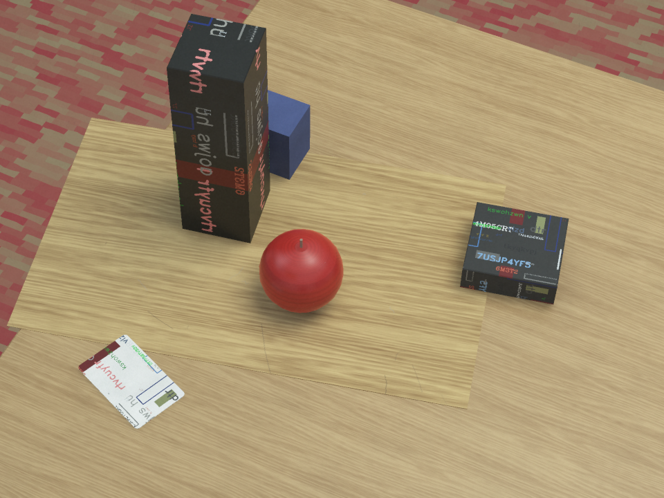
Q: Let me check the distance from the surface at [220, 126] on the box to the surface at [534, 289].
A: ~1.1 feet
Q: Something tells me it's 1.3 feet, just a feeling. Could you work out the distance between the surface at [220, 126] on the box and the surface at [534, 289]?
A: ~1.1 feet
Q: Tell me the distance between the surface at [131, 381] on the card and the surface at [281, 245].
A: ~0.6 feet
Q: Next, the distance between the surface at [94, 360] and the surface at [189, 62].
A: ~0.9 feet
